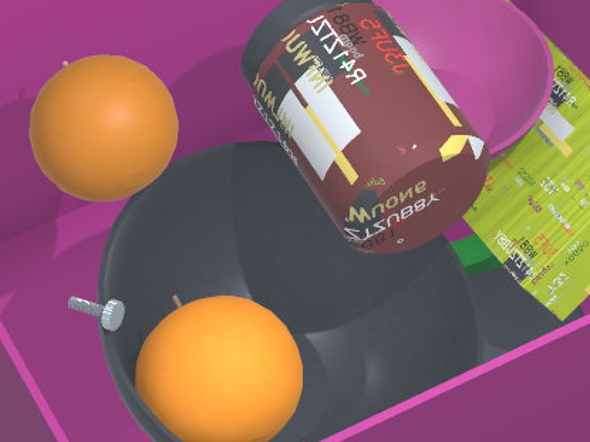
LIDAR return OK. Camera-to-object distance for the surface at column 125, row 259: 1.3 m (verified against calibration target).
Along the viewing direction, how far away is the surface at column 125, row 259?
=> 1.3 m.
